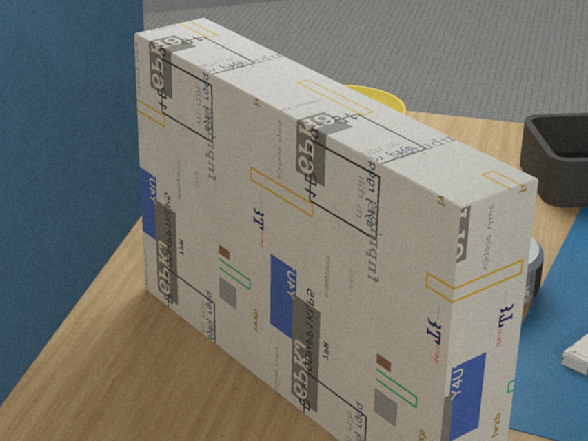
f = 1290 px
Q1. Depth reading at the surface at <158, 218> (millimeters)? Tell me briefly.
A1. Maybe 911 mm.

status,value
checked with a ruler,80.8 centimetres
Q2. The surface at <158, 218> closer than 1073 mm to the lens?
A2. yes

